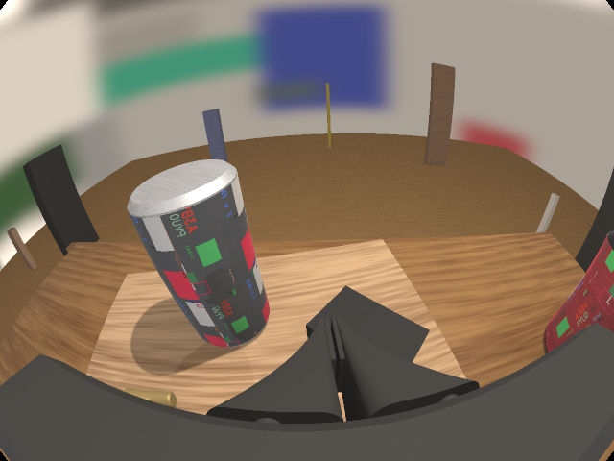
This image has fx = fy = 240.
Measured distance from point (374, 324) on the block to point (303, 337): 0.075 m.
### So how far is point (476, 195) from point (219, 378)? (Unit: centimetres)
328.5 cm

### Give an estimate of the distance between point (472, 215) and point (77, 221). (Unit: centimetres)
446.8 cm

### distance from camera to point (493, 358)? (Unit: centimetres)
15.9 cm

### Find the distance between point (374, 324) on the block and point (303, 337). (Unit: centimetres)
7.5 cm

